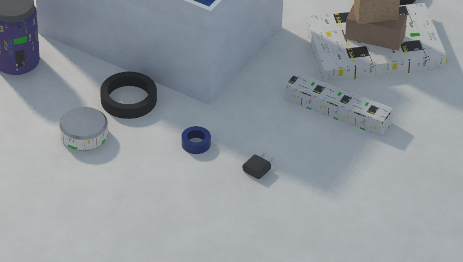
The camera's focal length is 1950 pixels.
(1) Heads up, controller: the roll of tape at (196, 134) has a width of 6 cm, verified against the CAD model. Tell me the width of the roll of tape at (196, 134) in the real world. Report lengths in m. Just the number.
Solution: 0.06
